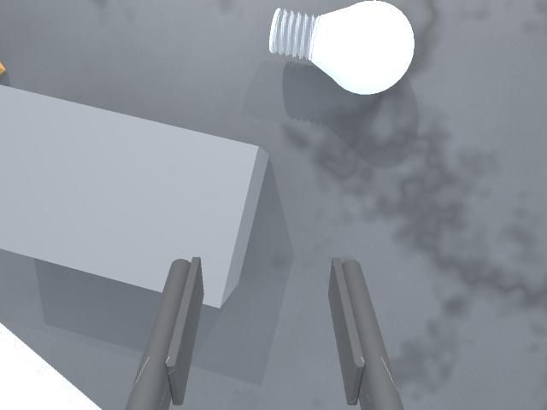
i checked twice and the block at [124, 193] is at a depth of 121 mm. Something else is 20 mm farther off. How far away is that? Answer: 141 mm
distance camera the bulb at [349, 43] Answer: 118 mm
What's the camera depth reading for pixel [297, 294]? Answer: 148 mm
